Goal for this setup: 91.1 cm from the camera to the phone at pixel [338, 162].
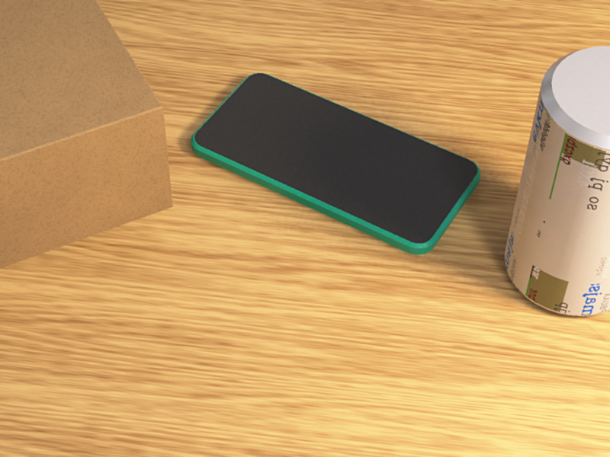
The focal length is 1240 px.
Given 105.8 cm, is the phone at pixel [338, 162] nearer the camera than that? yes
